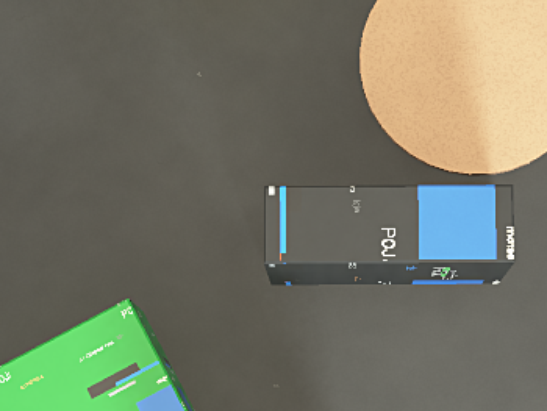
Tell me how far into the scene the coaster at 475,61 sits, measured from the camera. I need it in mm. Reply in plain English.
The coaster at 475,61 is at a depth of 718mm.

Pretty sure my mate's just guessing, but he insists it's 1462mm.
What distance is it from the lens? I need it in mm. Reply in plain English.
Relative to the camera, the coaster at 475,61 sits at a depth of 718mm.

